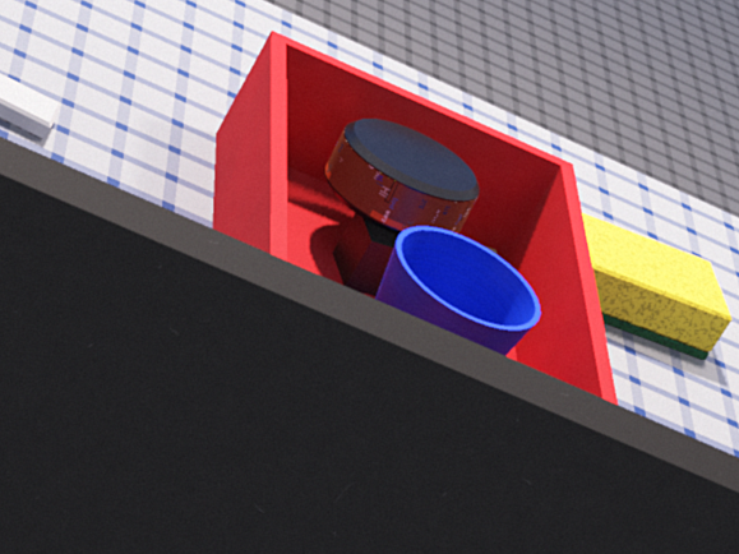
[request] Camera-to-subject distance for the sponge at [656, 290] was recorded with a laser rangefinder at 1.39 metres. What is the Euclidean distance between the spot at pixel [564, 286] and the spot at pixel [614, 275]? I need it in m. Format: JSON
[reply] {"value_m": 0.09}
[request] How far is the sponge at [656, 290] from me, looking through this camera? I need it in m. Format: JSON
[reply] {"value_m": 1.39}
